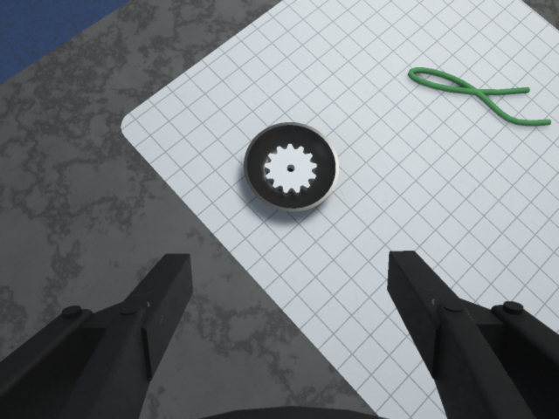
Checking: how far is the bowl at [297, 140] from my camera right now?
about 41 centimetres

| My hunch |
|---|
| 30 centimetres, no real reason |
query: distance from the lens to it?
about 41 centimetres

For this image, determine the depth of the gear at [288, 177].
about 40 centimetres

